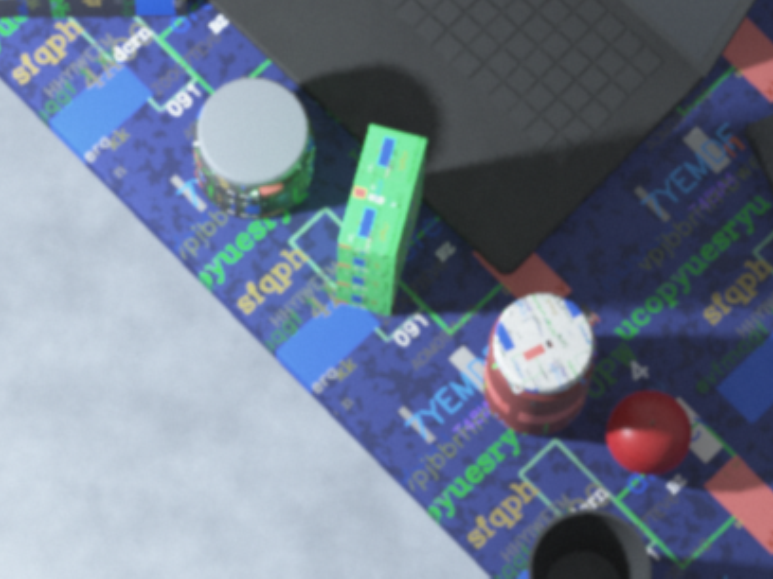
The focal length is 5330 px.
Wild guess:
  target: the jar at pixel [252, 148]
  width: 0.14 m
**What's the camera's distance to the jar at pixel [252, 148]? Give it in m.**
3.85 m

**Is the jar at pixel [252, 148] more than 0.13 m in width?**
No

